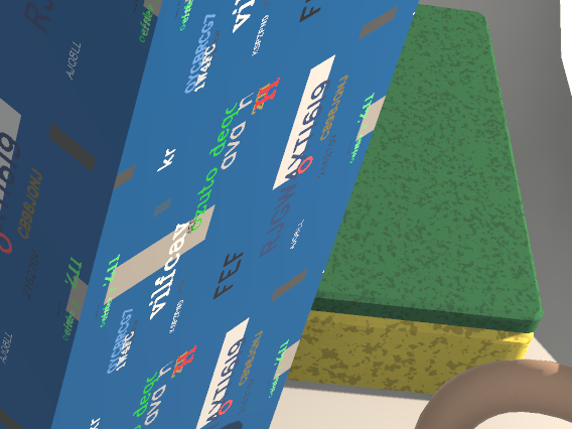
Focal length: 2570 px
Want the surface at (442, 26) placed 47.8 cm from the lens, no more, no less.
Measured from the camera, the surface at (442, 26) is 59.8 cm away.
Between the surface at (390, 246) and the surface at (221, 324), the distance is 9.8 cm.
